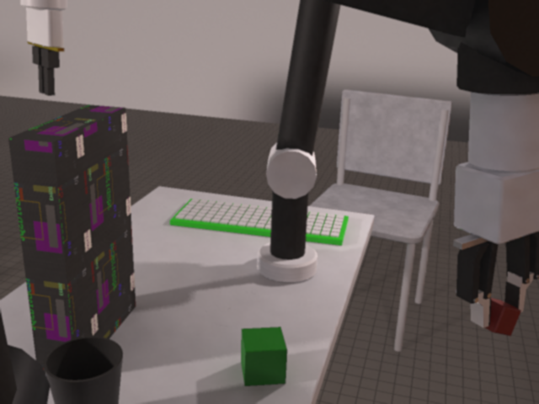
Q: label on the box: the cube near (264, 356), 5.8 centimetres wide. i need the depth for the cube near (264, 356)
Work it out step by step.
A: Physical size = 5.8 cm, as given
Edges: (240, 357), (286, 355)
Size in the image = √((286 - 240)² + (357 - 355)²) = 46 px
Focal length ≈ 610 px
Depth = focal length × physical size / size in the image = 610 × 5.8 / 46 = 76.9 cm
